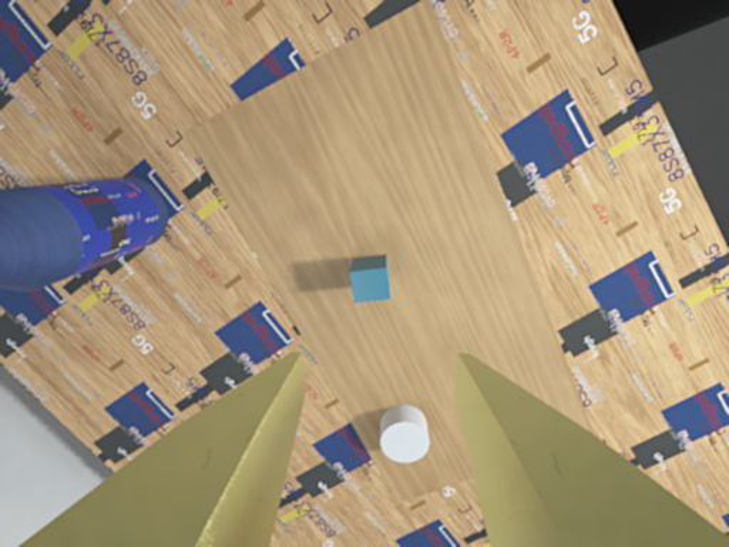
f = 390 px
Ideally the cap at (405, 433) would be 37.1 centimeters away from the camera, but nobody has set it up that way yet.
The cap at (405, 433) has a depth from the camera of 39.9 centimeters.
